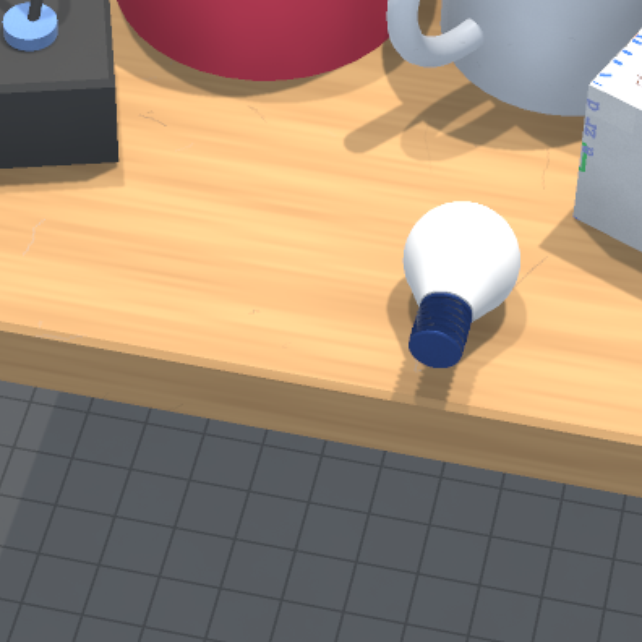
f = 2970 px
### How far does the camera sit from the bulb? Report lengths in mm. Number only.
895

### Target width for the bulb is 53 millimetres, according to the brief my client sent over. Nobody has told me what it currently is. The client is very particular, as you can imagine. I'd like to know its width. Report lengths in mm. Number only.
32

